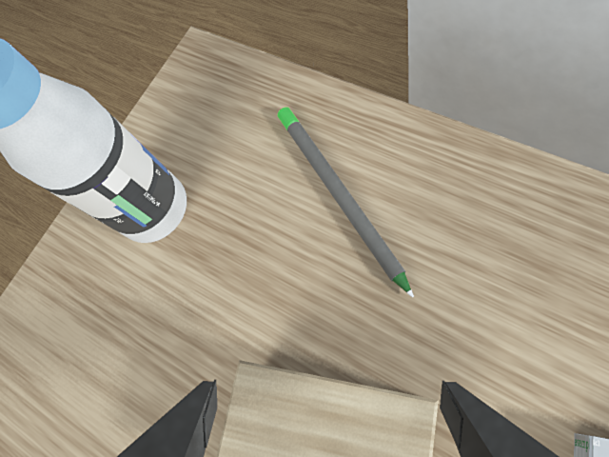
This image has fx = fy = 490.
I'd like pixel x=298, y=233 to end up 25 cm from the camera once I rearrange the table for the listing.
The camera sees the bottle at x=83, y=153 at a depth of 19.7 cm.
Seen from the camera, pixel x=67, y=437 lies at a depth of 24.7 cm.
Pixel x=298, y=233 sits 25.9 cm from the camera.
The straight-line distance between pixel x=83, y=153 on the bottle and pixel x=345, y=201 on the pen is 12.4 cm.
